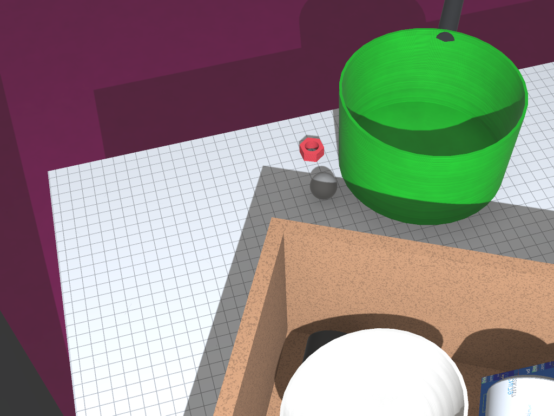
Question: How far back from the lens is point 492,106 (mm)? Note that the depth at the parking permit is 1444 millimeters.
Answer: 922

